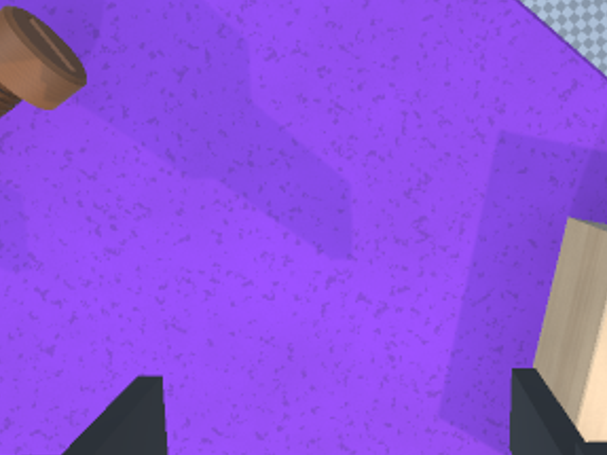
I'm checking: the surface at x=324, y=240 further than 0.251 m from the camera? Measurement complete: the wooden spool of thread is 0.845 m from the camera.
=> no
